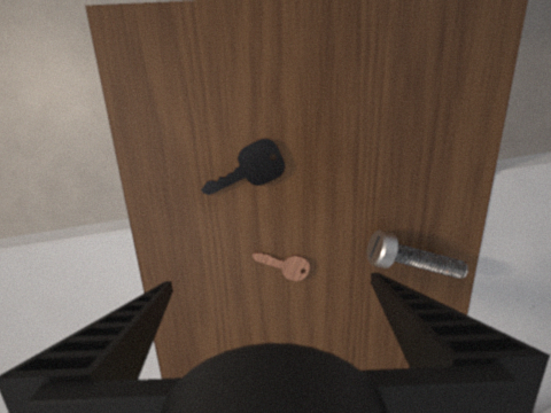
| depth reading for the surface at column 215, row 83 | 16.3 centimeters |
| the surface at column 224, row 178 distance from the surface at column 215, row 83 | 5.4 centimeters |
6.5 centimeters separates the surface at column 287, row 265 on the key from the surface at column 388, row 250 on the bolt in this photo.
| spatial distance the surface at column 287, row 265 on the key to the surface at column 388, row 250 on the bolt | 6.5 centimeters |
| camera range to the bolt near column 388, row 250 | 17.4 centimeters |
